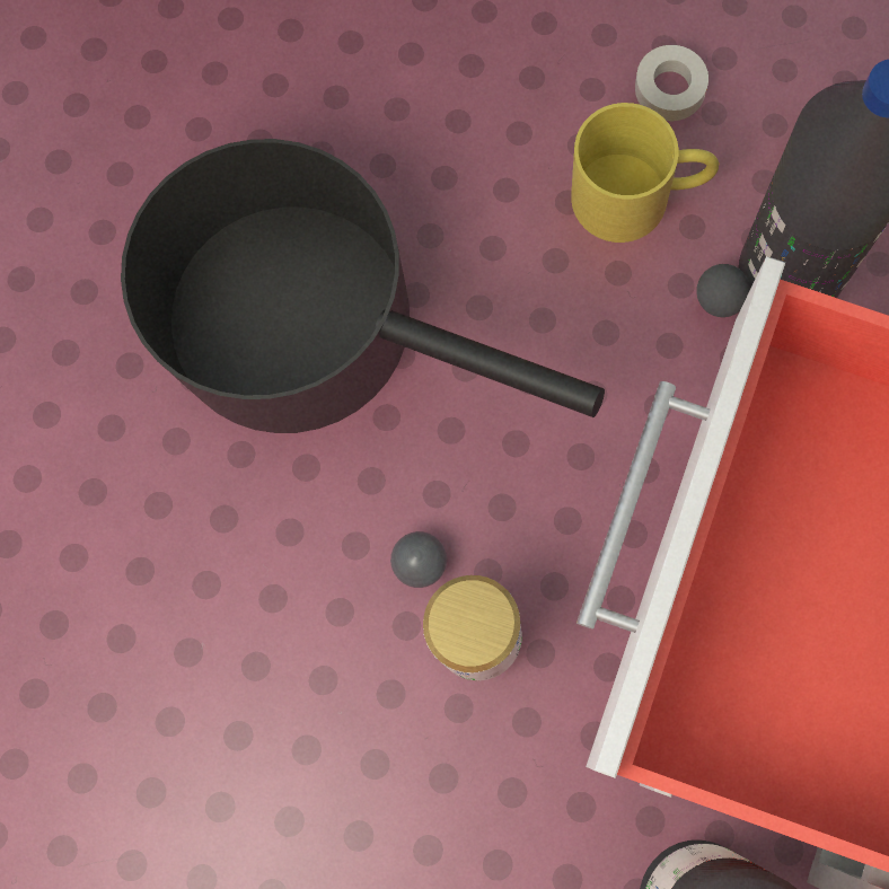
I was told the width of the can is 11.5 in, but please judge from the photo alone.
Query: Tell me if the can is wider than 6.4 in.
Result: No
